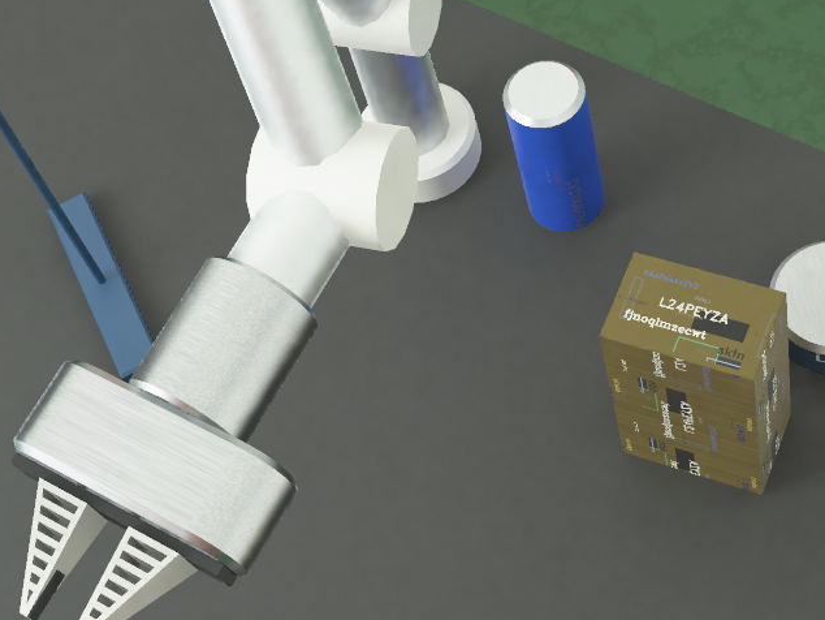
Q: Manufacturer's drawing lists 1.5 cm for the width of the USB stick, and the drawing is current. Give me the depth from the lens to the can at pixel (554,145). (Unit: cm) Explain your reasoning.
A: Actual span ≈ 5.2 cm
Opposite edges: (516, 153), (594, 138)
Apparent span = √((594 - 516)² + (153 - 138)²) = 79 px
Focal length ≈ 1900 px
Depth = focal length · actual span / apparent span = 1900 · 5.2 / 79 = 125.1 cm
